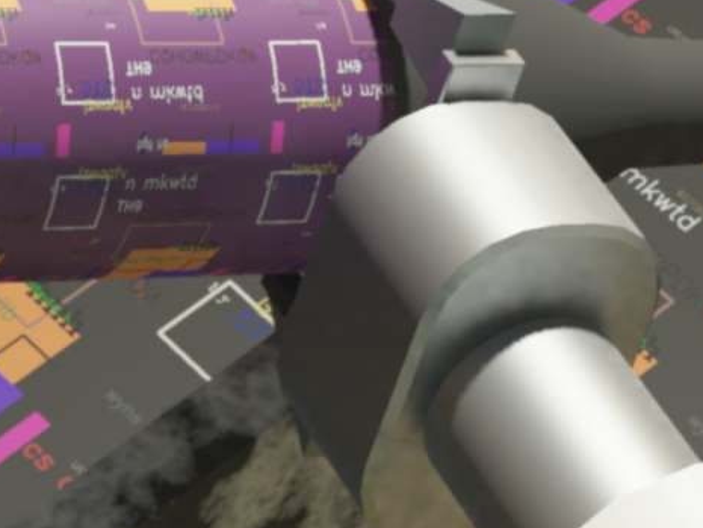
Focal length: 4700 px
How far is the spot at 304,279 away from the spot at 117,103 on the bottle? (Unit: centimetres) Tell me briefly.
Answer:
~5.7 centimetres
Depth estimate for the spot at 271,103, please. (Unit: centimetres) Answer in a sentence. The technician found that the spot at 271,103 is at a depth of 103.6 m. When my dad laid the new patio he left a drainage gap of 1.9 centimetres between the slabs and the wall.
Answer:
I think there's been a mix-up: it looks like 103.6 centimetres, not 103.6 m.
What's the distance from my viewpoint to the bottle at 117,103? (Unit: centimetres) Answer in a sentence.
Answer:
I'd say 101.6 centimetres.
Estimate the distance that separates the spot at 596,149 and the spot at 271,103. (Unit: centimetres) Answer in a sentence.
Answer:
The distance is about 9.7 centimetres.
